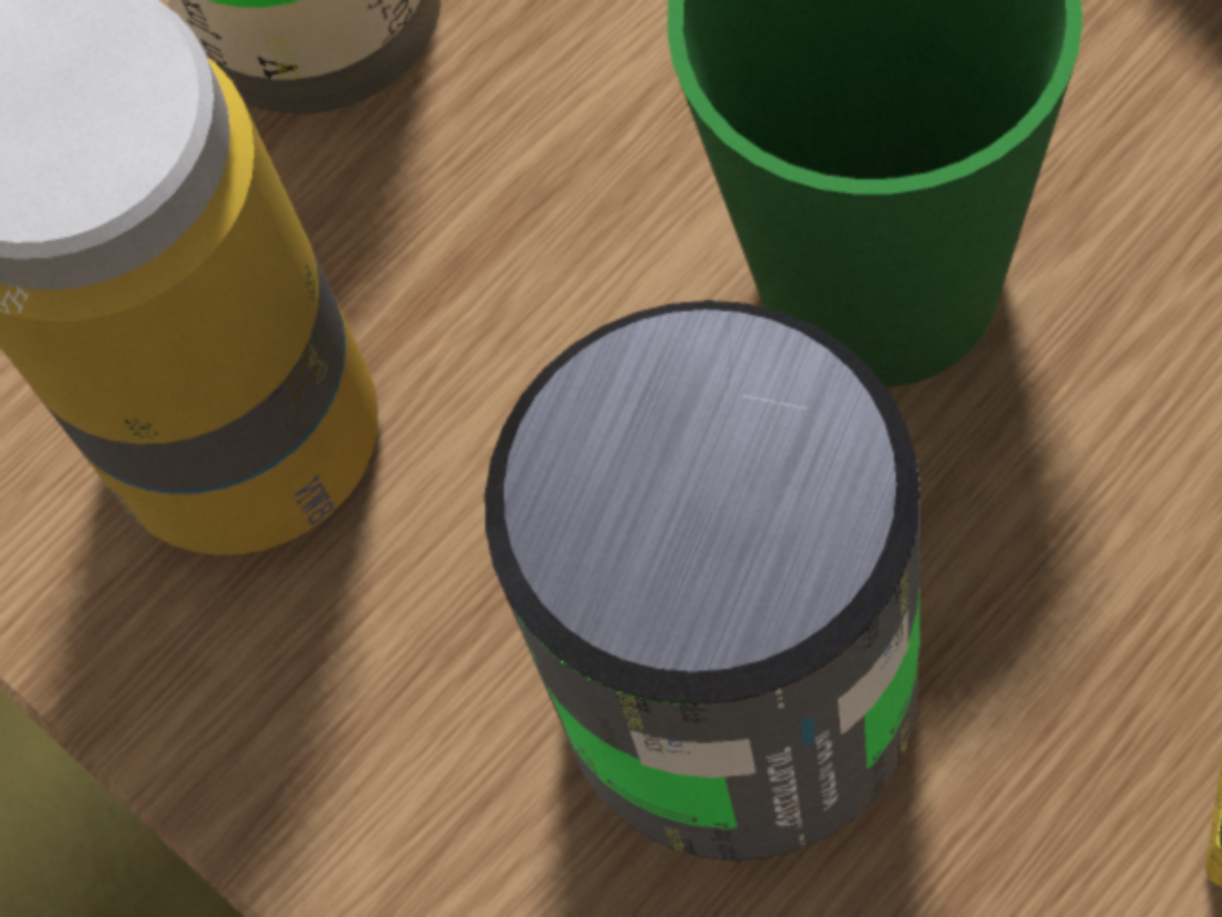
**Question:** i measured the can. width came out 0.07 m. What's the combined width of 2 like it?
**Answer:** Going by the figure you gave, it's 0.14 m.

